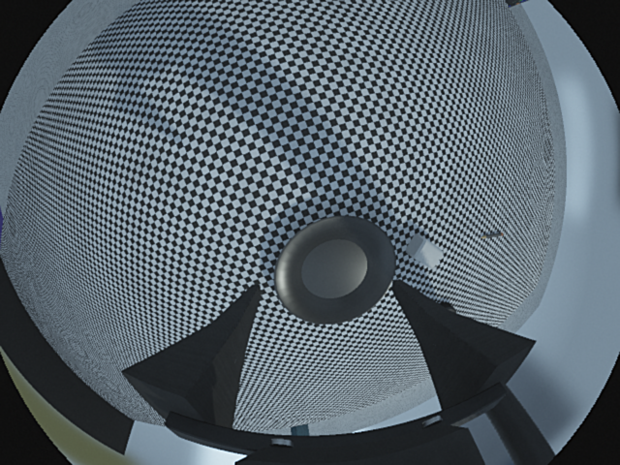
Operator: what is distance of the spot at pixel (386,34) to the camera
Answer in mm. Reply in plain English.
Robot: That's 160 mm.
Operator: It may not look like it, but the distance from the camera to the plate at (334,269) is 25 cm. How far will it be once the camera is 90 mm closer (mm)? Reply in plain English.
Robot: Going by the figure you gave, it's 160 mm.
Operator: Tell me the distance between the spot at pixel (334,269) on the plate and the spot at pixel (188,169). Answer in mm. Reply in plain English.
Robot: It comes to 208 mm.
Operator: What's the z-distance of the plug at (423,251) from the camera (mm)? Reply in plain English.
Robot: The depth is 233 mm.
